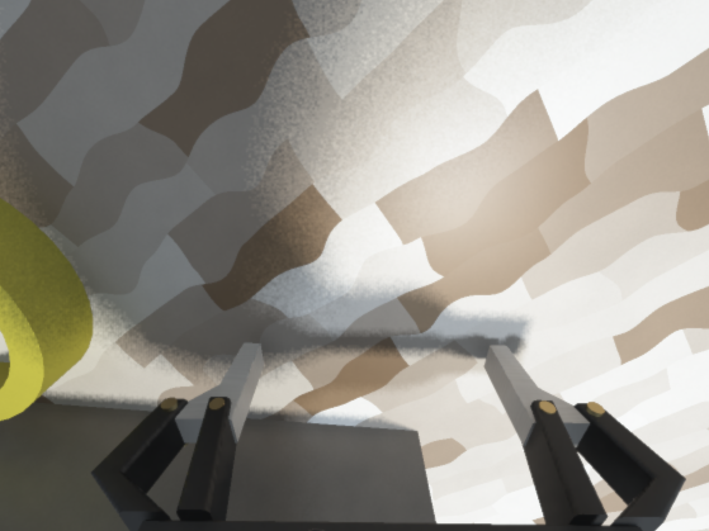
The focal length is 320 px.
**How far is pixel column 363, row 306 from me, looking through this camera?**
127 mm

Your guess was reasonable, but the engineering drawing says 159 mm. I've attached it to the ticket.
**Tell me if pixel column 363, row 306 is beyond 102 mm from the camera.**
Yes

